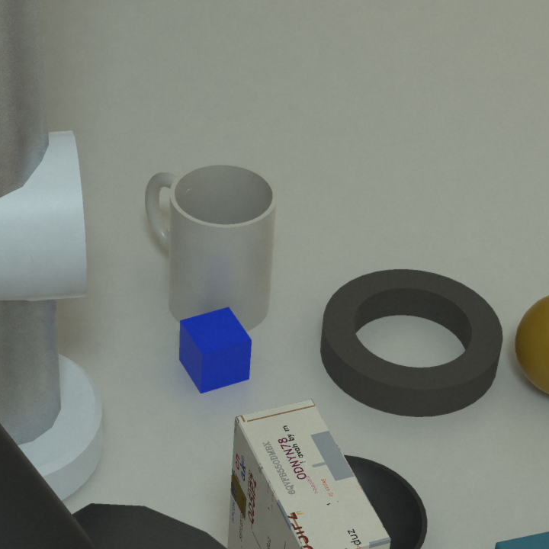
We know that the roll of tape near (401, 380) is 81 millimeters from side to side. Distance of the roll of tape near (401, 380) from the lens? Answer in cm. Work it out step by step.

Physical span ≈ 8.1 cm (from the question)
Edge pixels: (322, 325), (498, 360)
Span in pixels = √((498 − 322)² + (360 − 325)²) = 179 px
Focal length ≈ 1560 px
Depth = focal length × physical span / span in pixels = 1560 × 8.1 / 179 = 70.6 cm
